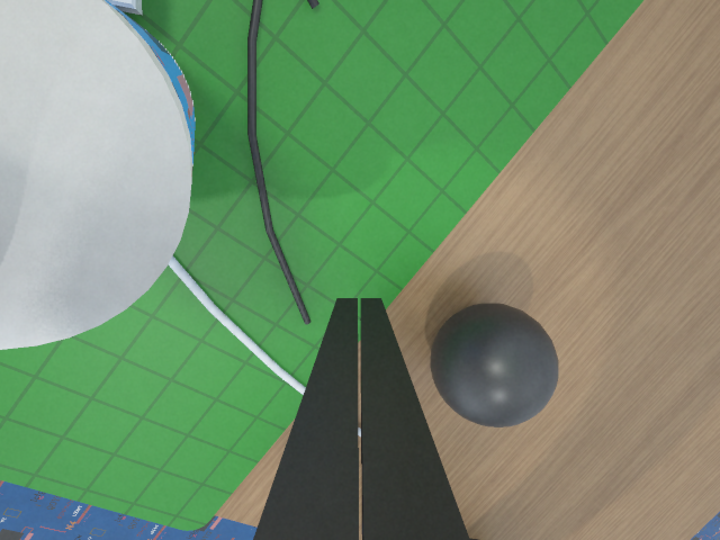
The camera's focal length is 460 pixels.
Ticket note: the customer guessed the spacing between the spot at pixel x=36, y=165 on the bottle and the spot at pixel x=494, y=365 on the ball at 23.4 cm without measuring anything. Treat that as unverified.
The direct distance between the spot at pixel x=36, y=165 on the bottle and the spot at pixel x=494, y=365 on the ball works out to 18.9 cm.
